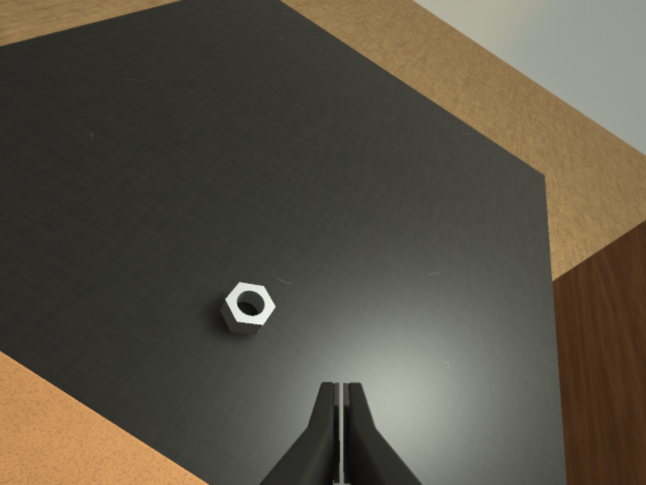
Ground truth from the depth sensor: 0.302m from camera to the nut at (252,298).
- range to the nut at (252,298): 0.302m
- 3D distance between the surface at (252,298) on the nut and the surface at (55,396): 0.135m
